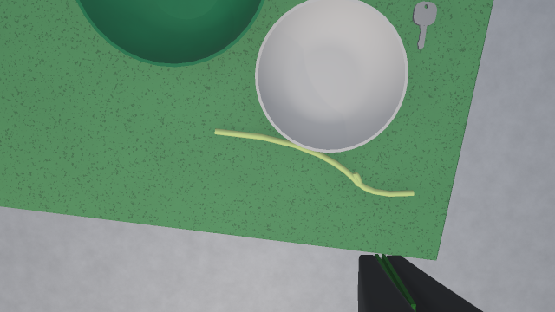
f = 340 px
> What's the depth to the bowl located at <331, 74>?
Looks like 368 millimetres.
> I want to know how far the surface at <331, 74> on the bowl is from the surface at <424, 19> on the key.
Approximately 111 millimetres.
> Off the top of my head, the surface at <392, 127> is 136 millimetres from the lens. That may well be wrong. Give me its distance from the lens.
It's roughly 381 millimetres from the lens.
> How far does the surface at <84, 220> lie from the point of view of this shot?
1192 millimetres.
